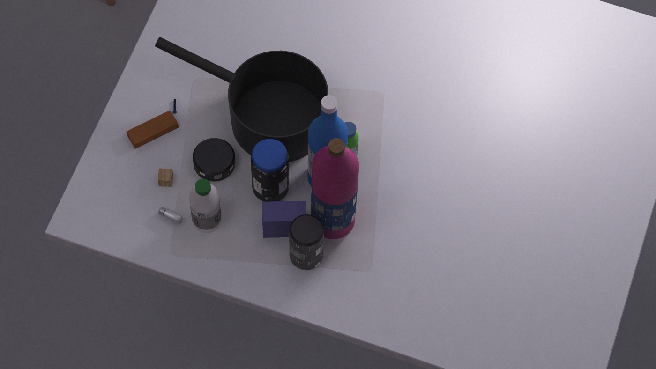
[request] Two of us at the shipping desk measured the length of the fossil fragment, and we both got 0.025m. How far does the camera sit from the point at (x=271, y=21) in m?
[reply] 3.28m
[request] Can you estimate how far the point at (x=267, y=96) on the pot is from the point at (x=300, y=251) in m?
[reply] 0.4m
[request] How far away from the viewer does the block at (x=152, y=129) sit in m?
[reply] 3.13m
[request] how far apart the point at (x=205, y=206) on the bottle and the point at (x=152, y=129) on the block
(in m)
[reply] 0.26m
